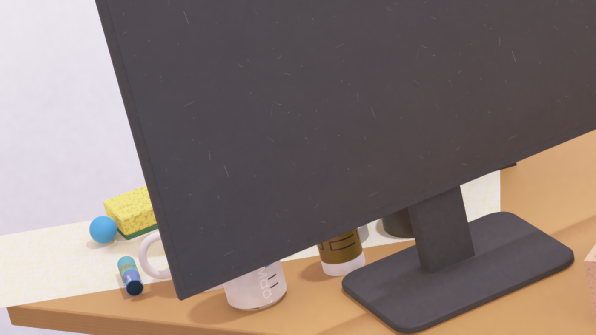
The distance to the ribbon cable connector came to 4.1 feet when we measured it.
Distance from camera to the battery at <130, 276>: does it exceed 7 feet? yes
